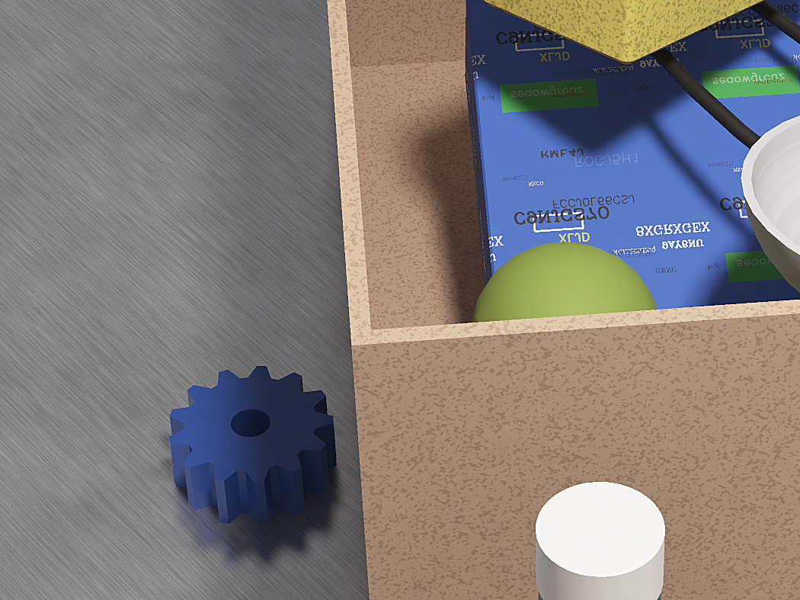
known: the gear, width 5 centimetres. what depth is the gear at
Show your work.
Real size = 5.0 cm (your figure)
Edges: (170, 456), (334, 436)
Size in pixels = √((334 − 170)² + (456 − 436)²) = 165 px
Focal length ≈ 2900 px
Distance = focal length × real size ÷ size in pixels = 2900 × 5.0 ÷ 165 = 87.9 cm
